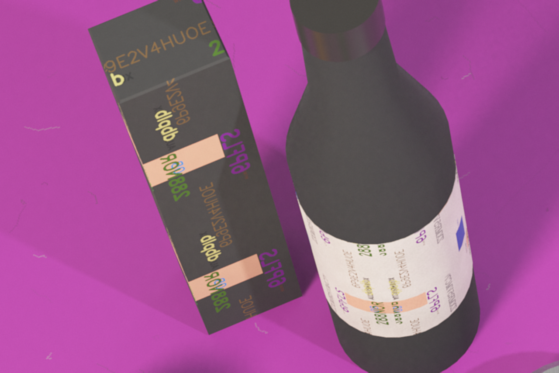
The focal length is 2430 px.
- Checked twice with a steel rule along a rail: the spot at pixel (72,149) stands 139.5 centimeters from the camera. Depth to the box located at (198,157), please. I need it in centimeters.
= 117.7
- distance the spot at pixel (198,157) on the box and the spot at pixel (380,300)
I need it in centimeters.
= 11.8
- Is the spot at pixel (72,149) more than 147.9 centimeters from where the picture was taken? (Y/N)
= N.
